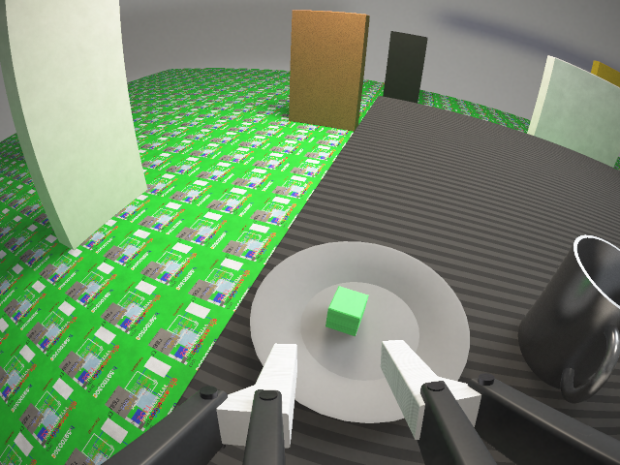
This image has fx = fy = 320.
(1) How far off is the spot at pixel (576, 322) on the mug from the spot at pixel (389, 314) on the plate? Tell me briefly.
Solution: Looks like 13.9 cm.
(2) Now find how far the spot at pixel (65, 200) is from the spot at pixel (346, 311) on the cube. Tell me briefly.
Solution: About 131.1 cm, straight-line.
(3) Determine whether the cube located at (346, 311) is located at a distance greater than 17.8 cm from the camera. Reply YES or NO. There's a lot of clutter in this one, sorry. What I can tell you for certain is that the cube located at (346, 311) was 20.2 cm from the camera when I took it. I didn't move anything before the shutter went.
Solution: YES.
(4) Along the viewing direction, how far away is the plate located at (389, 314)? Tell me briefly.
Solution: 22.8 cm.
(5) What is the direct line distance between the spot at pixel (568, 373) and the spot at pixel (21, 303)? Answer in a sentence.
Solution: It comes to 149.1 cm.
